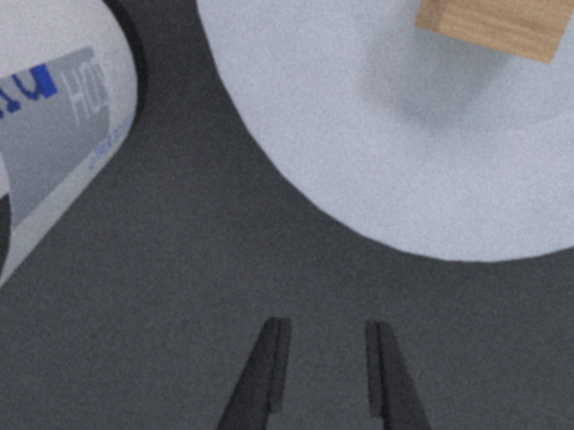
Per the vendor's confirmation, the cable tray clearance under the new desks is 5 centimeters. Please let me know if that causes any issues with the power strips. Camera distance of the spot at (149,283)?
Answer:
17 centimeters
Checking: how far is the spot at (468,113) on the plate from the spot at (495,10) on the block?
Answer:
4 centimeters
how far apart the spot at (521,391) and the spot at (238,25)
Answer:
21 centimeters
